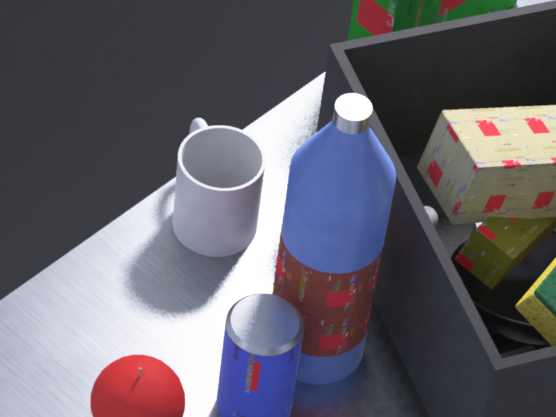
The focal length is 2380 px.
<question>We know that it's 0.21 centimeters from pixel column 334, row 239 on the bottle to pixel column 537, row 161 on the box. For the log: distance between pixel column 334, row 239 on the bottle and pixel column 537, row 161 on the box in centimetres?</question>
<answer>0.21 centimeters can't be right. It looks like about 21 centimeters.</answer>
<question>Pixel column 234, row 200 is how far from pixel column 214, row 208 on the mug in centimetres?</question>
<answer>2 centimeters.</answer>
